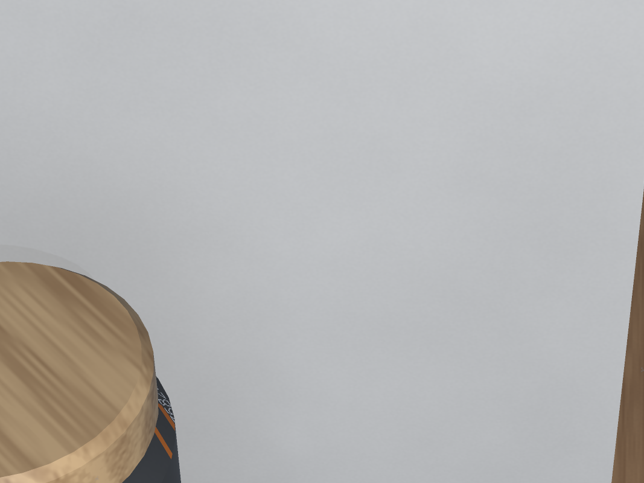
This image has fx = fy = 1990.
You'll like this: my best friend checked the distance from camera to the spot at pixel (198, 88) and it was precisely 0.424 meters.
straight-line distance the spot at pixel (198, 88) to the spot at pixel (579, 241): 0.092 meters
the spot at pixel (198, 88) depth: 0.424 meters
